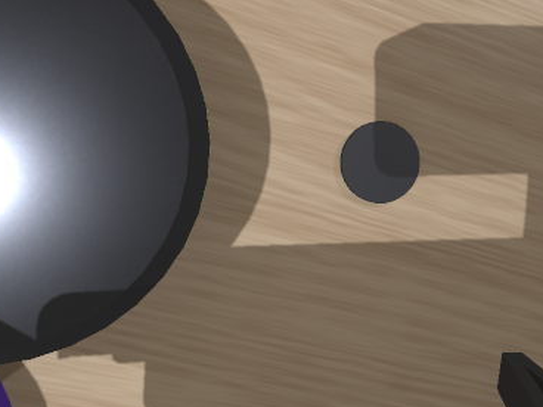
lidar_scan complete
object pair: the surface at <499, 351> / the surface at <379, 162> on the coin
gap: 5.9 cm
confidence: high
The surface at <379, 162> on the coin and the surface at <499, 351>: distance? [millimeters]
A string stretched from the surface at <379, 162> on the coin to the surface at <499, 351> would measure 59 mm.
